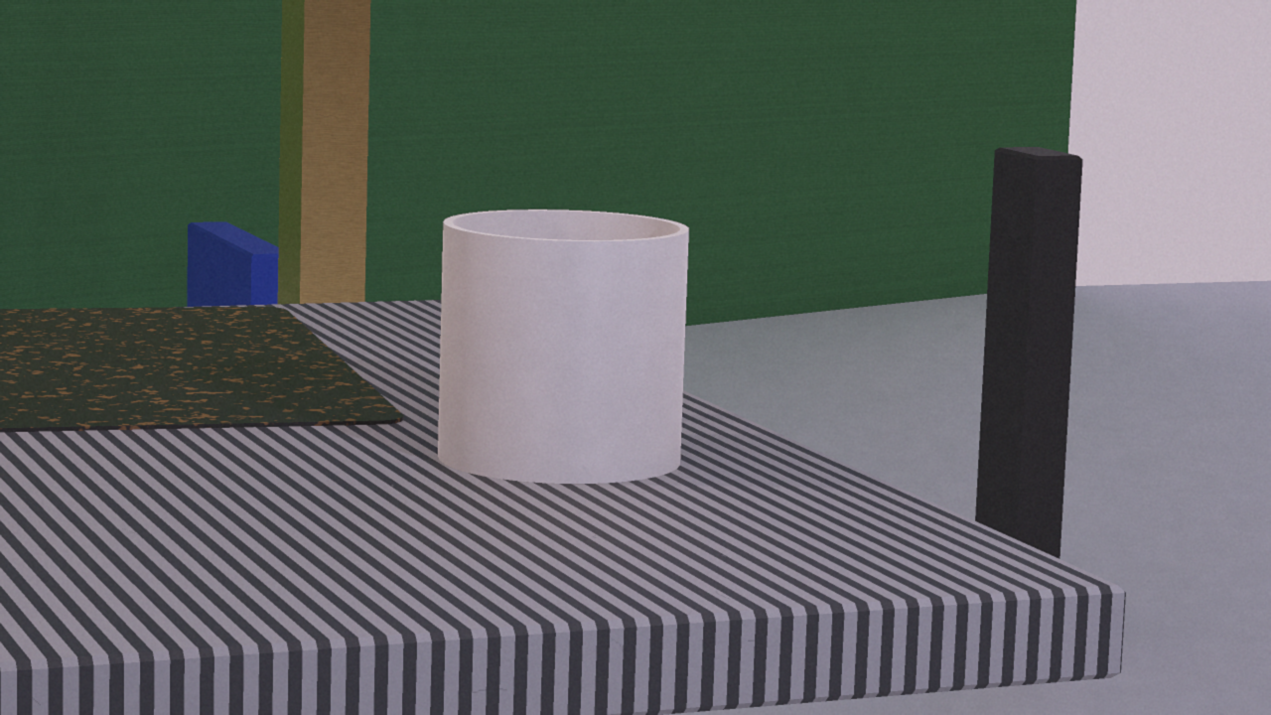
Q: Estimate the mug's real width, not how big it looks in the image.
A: about 8.2 centimetres
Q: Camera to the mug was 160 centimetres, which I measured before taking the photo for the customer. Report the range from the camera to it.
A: 160 centimetres
